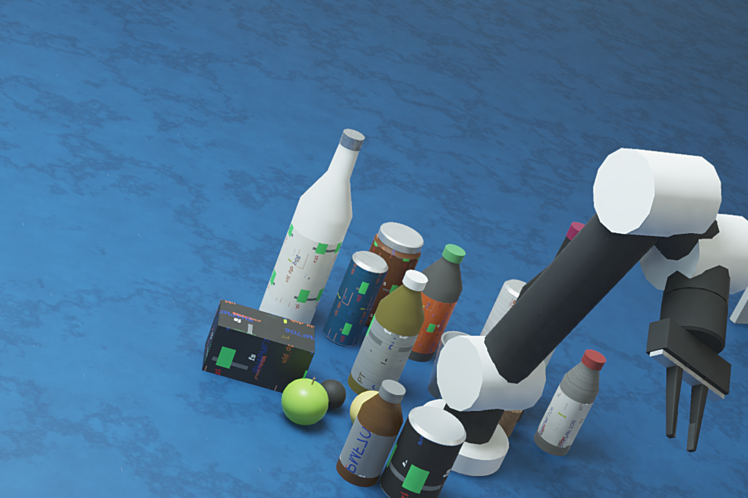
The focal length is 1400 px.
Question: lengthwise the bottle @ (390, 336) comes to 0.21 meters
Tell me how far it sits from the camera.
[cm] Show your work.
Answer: True span: about 21.0 cm (given)
Edges: (367, 391), (418, 272)
Span in pixels = sqrt((418 - 367)^2 + (391 - 272)^2) = 129 px
Distance from the camera = focal length * true span / span in pixels = 1400 * 21.0 / 129 = 227.9 cm
